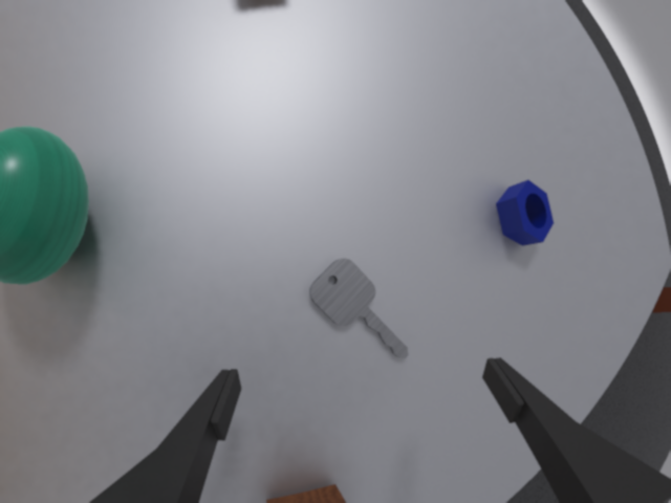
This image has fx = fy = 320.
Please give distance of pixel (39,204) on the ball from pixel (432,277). Roughly 16.1 cm.
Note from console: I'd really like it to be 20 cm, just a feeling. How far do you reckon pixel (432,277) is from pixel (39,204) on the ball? Roughly 16.1 cm.
